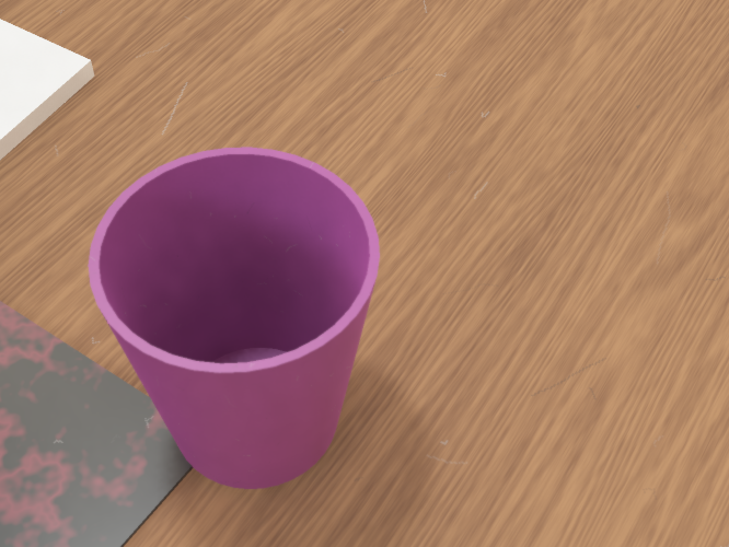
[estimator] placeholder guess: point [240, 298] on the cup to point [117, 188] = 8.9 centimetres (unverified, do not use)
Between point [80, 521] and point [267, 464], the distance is 6.9 centimetres.
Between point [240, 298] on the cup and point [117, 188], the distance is 10.7 centimetres.
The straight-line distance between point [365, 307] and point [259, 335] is 10.1 centimetres.
